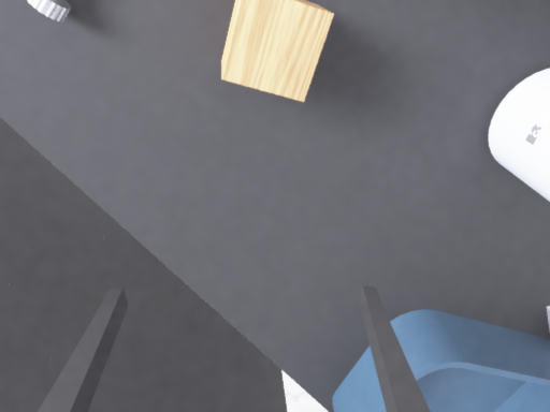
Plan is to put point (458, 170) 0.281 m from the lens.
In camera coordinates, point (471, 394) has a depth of 0.452 m.
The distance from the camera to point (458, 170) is 0.3 m.
